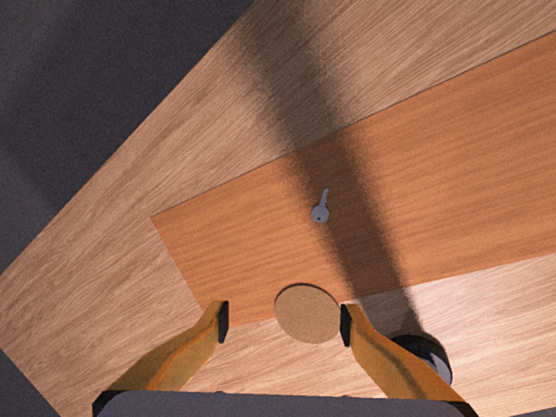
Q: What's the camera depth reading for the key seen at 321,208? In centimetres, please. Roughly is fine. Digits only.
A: 38
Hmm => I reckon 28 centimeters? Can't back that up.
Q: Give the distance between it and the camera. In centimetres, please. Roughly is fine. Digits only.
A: 38
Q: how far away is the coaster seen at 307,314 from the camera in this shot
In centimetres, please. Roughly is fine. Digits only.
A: 44
